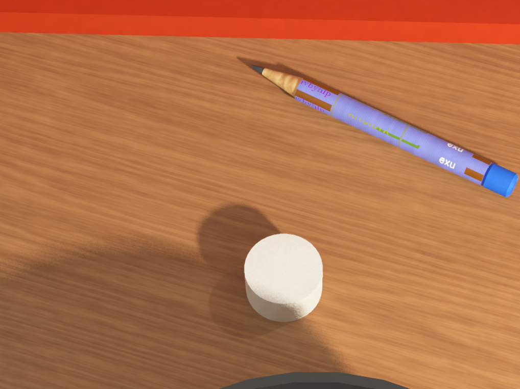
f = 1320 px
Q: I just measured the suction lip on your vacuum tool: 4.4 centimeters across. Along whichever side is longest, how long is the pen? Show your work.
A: Distance ≈ 45.5 cm
Edge pixels: (251, 65), (514, 187)
Size in the image = √((514 − 251)² + (187 − 65)²) = 290 px
Actual size = distance × size in the image / focal length = 45.5 × 290 / 1320 = 10.0 cm
